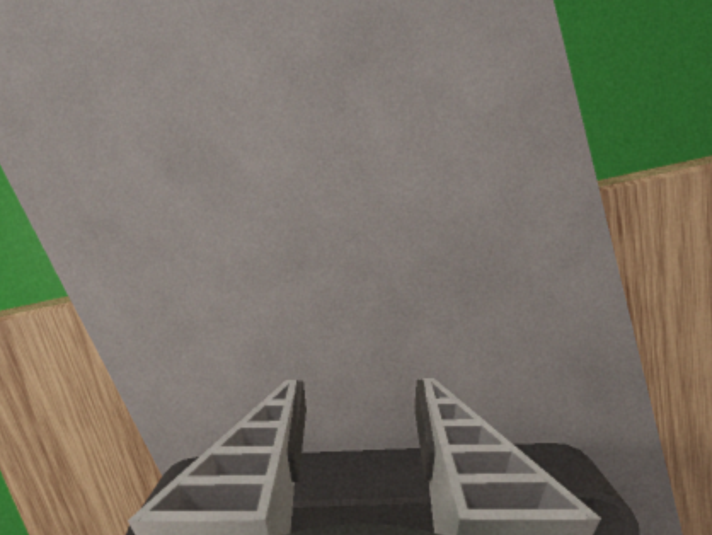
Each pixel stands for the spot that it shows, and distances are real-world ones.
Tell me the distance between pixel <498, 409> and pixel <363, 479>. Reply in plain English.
Around 7.6 centimetres, point to point.
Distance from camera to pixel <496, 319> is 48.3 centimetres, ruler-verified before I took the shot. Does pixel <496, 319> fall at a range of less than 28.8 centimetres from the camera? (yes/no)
No
